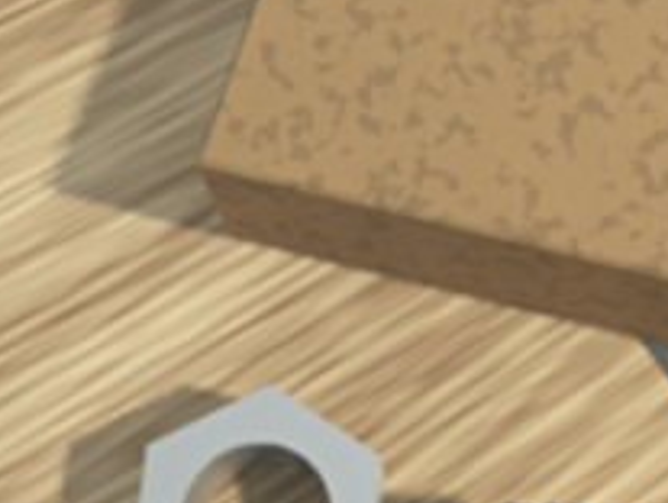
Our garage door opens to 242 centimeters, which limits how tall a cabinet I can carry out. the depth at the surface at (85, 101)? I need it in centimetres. Around 22 cm.
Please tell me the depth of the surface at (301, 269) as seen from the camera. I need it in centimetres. Close to 20.8 cm.
